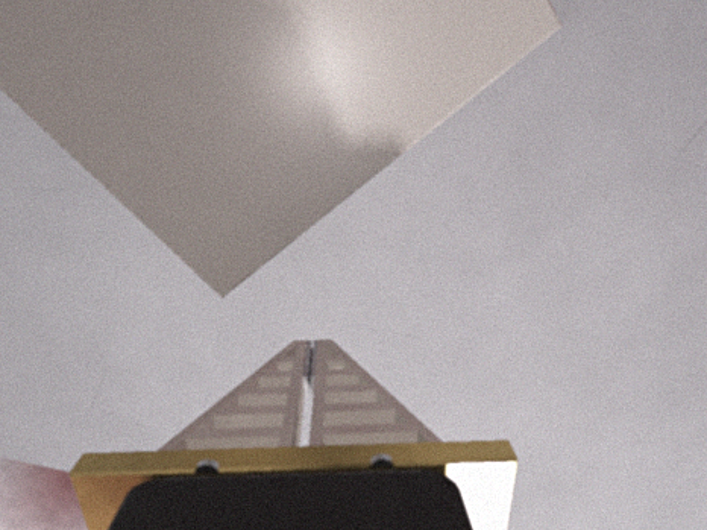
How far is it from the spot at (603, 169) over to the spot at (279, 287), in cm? 14.1 cm
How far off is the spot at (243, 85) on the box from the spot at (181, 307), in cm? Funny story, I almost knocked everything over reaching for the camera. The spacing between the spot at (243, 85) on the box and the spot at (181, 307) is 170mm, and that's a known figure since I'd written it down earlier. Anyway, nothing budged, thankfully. 17 cm
